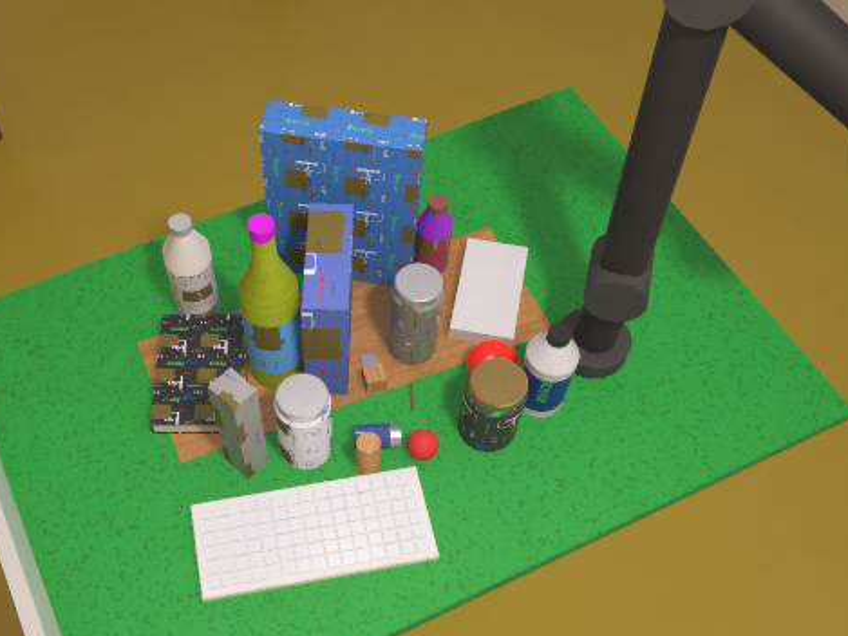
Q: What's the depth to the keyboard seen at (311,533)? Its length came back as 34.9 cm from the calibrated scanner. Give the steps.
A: Real size ≈ 34.9 cm (given)
Endpoints: (198, 553), (428, 513)
Size in the image = √((428 − 198)² + (553 − 513)²) = 233 px
Focal length ≈ 940 px
Depth = focal length × real size / size in the image = 940 × 34.9 / 233 = 140.8 cm
